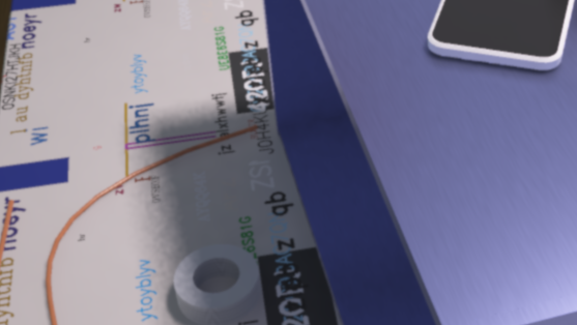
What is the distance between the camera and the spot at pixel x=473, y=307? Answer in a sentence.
Along the camera's viewing axis, the spot at pixel x=473, y=307 is 421 mm out.
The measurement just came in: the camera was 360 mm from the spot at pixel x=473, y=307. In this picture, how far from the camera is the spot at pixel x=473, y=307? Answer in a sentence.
The camera sees the spot at pixel x=473, y=307 at a depth of 360 mm.
